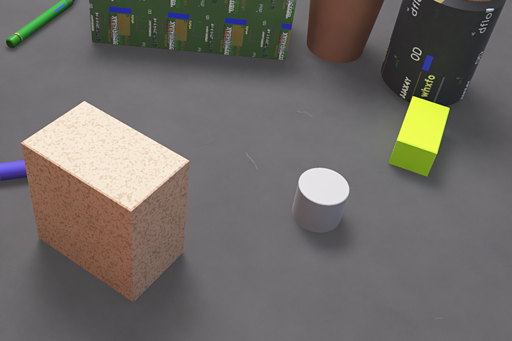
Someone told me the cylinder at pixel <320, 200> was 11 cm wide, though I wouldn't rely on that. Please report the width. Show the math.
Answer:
Depth: about 44.7 cm
Edges: (296, 192), (344, 207)
Apparent size = sqrt((344 - 296)^2 + (207 - 192)^2) = 50 px
Focal length: about 640 px
True size = depth * apparent size / focal length = 44.7 * 50 / 640 = 3.5 cm
